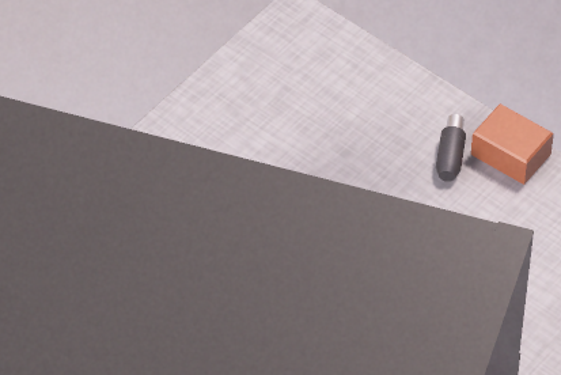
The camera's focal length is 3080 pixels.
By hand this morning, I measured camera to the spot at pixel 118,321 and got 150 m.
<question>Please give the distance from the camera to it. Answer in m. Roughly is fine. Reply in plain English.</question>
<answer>It looks closer to 1.14 m, so I'd double-check that 150 m.</answer>
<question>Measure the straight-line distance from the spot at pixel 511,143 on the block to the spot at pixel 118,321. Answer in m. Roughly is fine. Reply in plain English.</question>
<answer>approx 0.85 m</answer>
